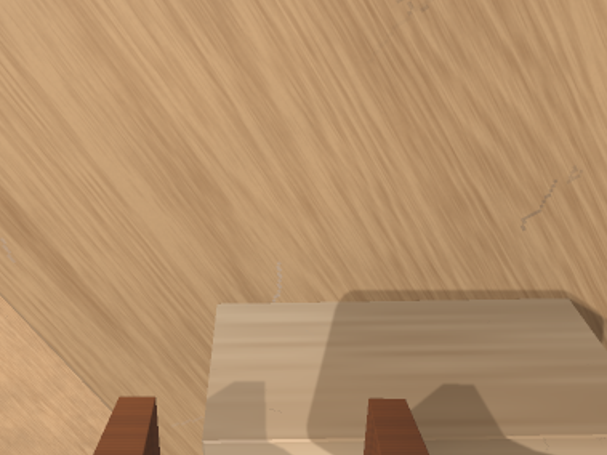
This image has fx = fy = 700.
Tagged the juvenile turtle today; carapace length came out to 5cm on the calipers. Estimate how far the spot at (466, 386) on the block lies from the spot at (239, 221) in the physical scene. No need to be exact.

6cm

